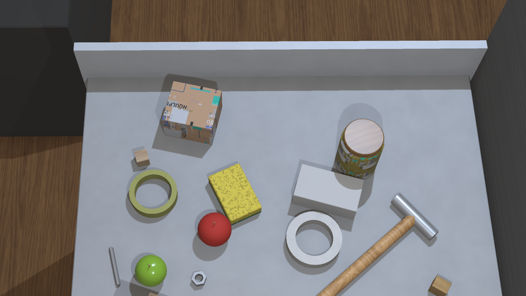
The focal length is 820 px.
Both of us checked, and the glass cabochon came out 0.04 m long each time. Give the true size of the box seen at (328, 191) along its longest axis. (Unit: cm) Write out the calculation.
Depth ≈ 165.4 cm
Edge pixels: (296, 183), (359, 200)
Size in pixels = √((359 − 296)² + (200 − 183)²) = 65 px
Actual size = depth × size in pixels ÷ focal length = 165.4 × 65 ÷ 820 = 13.1 cm
